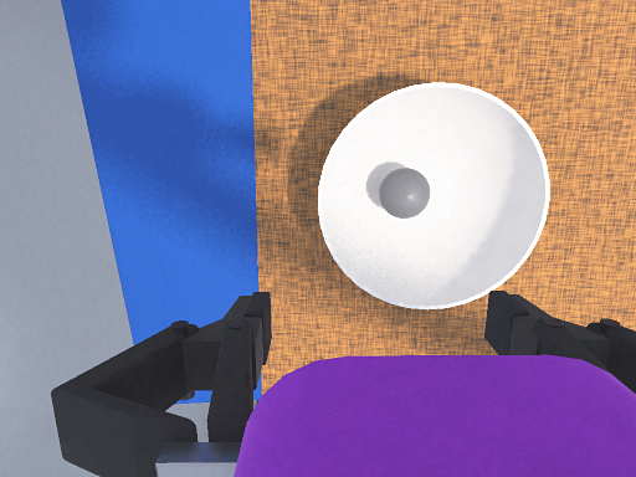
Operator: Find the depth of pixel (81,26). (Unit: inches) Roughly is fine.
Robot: 14in
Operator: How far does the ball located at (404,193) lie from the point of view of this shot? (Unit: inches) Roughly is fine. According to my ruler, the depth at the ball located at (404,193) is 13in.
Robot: 13in
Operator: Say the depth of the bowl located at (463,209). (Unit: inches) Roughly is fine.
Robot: 15in
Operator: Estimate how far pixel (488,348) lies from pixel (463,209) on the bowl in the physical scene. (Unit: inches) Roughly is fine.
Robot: 6in
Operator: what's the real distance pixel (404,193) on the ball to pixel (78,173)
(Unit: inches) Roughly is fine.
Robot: 37in
